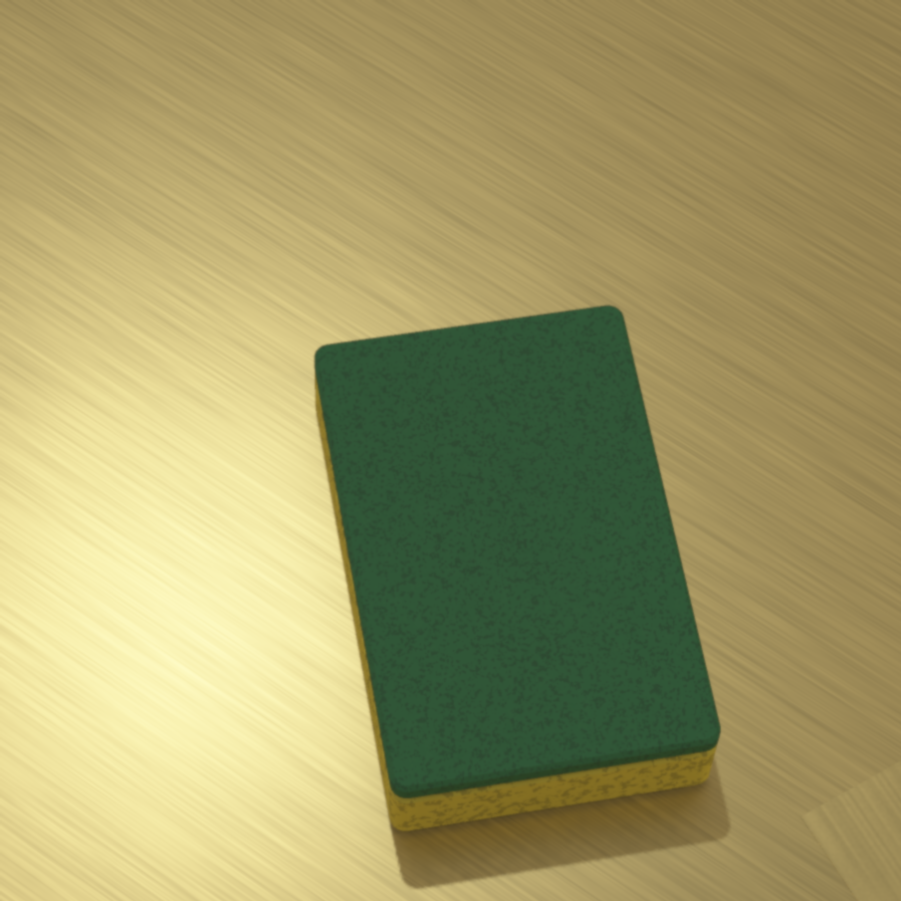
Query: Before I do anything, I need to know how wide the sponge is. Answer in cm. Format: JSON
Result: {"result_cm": 7}
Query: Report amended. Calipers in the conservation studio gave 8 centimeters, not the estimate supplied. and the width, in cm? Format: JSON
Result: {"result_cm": 8}
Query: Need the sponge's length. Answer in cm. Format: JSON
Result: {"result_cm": 12}
